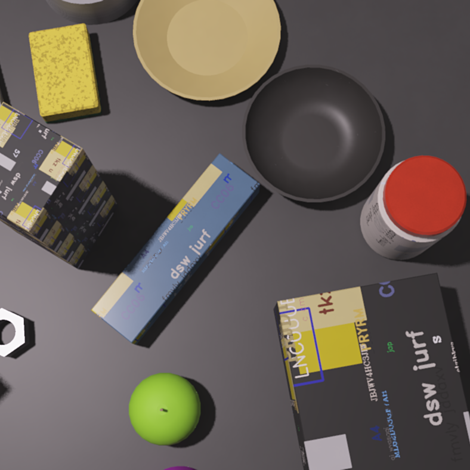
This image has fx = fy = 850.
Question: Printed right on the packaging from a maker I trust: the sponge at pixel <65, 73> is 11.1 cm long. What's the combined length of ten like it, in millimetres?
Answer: 1110

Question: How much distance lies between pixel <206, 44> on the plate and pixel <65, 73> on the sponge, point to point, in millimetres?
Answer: 175

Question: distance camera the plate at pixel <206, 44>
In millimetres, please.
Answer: 1038

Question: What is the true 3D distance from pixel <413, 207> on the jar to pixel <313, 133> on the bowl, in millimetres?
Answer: 210

